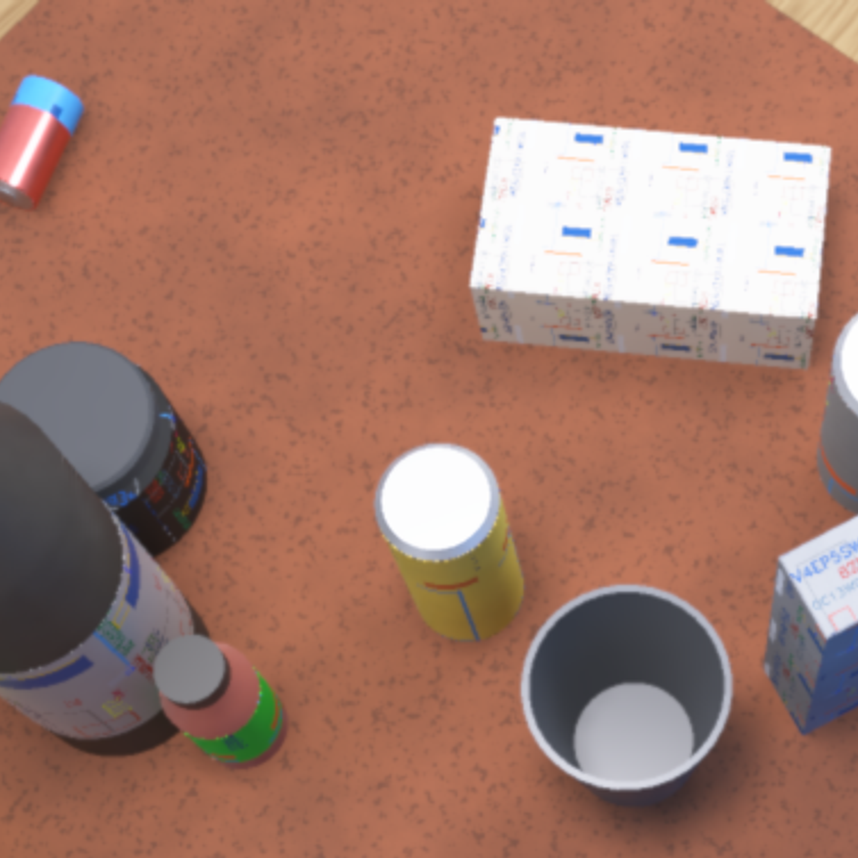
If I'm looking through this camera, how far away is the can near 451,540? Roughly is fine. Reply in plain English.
80 cm from the camera.
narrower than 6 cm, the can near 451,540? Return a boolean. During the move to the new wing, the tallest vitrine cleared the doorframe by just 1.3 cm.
true
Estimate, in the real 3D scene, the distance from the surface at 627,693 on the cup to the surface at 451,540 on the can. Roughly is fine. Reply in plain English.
Around 15 cm, point to point.
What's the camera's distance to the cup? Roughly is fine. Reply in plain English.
It's roughly 91 cm from the lens.
